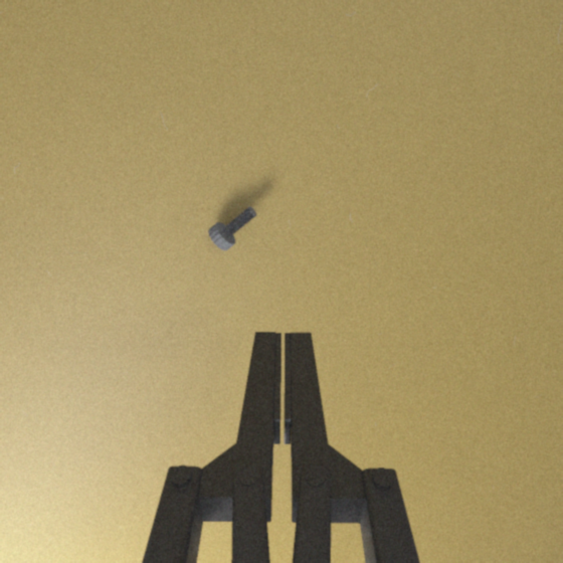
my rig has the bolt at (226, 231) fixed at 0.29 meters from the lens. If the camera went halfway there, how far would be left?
That would be 0.145 meters.
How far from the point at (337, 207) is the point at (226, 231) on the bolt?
I get 0.081 meters.
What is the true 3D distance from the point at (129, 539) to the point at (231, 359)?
I get 0.378 meters.
